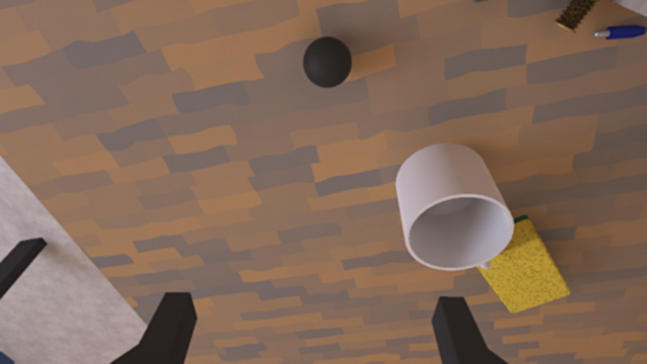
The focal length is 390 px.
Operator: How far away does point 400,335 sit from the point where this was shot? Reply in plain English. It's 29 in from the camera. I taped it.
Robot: The distance from the camera to point 400,335 is 29 in.
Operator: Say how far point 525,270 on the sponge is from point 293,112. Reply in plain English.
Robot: Straight-line distance, point 525,270 on the sponge to point 293,112: 15.1 in.
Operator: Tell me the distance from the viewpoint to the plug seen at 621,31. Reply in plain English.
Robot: The distance from the camera to the plug seen at 621,31 is 15.3 in.
